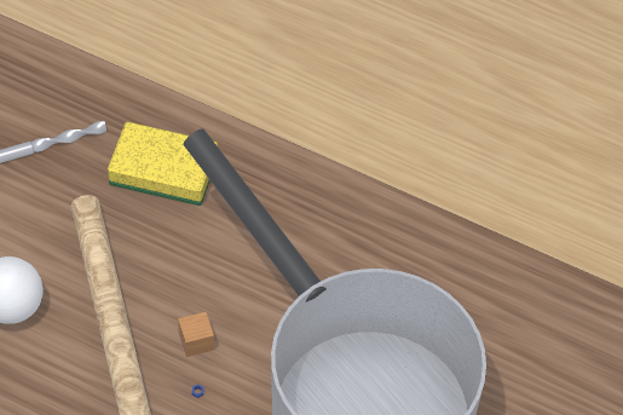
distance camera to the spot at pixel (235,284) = 5.9 ft.
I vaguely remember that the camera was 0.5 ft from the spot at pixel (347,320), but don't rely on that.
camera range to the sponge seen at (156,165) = 6.1 ft.
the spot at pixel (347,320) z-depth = 5.8 ft.
